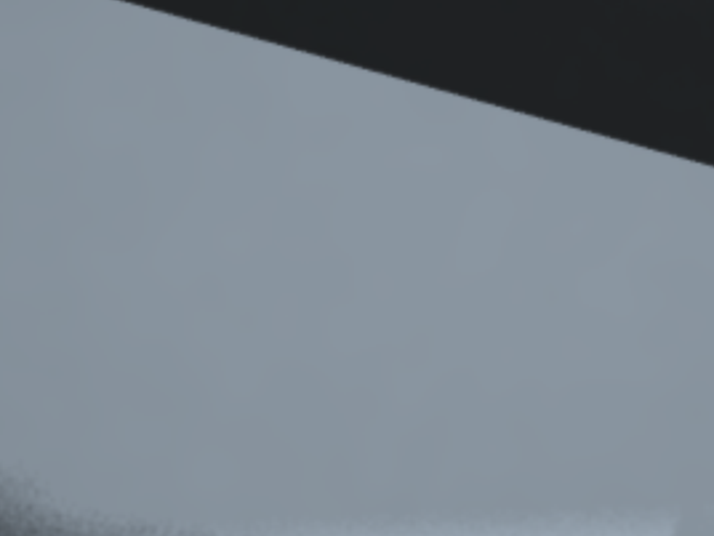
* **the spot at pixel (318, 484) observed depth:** 16.1 cm
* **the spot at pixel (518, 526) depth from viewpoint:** 16.3 cm
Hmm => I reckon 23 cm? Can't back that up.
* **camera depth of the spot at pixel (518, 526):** 16.3 cm
